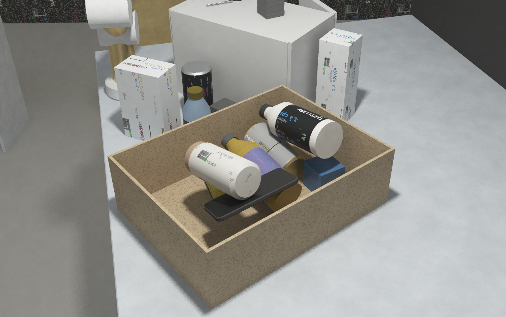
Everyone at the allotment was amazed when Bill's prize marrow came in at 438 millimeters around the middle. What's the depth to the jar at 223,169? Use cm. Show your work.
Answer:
Real span ~ 6.1 cm
Opposite edges: (214, 186), (231, 152)
Span in pixels = sqrt((231 - 214)**2 + (186 - 152)**2) = 38 px
Focal length ~ 580 px
Distance from the camera = focal length * real span / span in pixels = 580 * 6.1 / 38 = 93.1 cm
